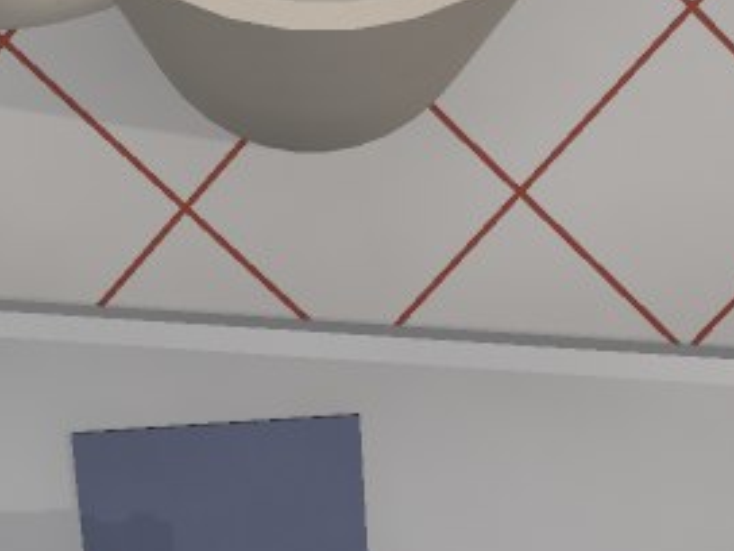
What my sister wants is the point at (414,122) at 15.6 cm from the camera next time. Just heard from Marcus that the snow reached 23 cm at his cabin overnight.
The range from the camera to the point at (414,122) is 21 cm.
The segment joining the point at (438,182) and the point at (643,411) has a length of 6.9 cm.
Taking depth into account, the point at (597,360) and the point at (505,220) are 5.3 cm apart.
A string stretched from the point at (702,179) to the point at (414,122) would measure 6.5 cm.
